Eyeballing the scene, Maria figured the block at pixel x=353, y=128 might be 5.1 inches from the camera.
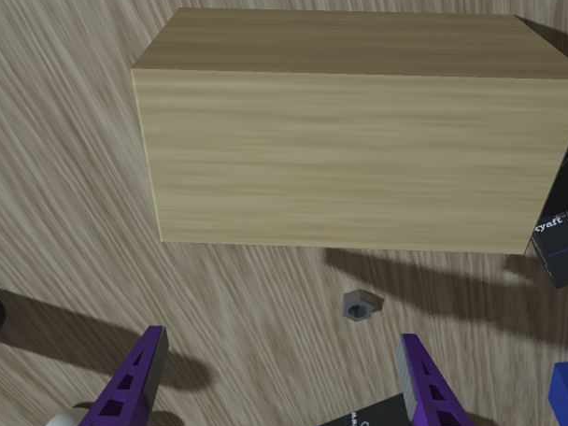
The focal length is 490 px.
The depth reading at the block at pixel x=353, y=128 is 4.4 inches.
